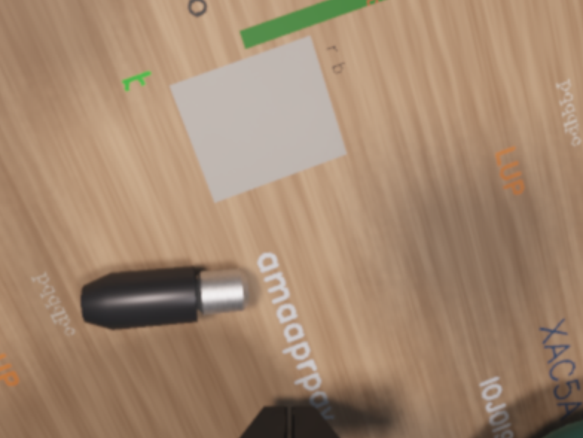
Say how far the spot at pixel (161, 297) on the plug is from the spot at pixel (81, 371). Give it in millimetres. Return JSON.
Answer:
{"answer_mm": 40}
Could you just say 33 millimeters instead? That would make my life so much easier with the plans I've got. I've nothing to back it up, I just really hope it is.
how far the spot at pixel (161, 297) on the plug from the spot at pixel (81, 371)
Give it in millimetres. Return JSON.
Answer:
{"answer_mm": 40}
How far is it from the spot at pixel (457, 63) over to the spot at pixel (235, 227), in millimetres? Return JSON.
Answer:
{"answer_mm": 76}
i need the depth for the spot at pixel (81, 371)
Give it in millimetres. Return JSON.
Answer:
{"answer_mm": 156}
